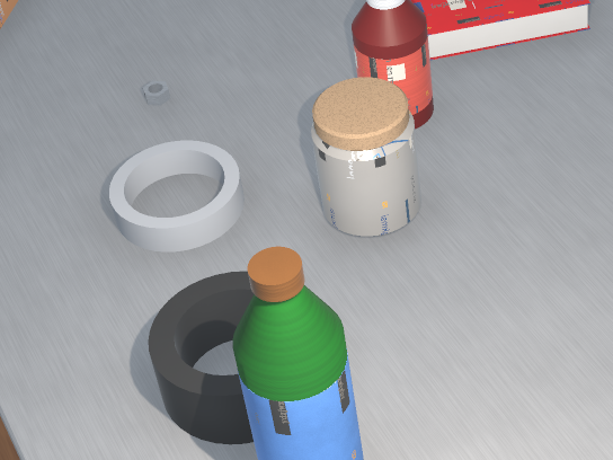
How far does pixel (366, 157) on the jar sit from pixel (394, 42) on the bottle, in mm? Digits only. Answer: 123
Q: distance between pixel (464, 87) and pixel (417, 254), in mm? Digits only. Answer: 193
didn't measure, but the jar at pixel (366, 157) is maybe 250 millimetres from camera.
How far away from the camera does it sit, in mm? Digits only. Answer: 1074
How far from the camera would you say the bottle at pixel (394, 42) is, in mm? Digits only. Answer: 1155
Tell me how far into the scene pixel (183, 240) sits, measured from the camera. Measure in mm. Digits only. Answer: 1137
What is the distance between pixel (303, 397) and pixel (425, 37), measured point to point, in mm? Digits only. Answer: 392
